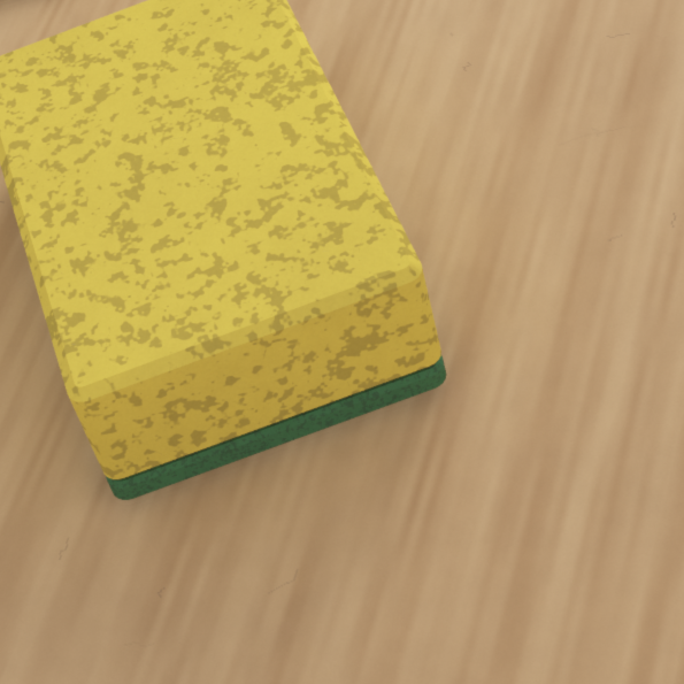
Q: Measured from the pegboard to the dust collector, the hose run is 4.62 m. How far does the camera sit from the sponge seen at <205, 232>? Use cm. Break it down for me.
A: Real span ~ 7.0 cm
Endpoints: (36, 287), (370, 164)
Span in pixels = sqrt((370 - 36)**2 + (287 - 164)**2) = 356 px
Focal length ~ 1930 px
Depth = focal length * real span / span in pixels = 1930 * 7.0 / 356 = 37.9 cm
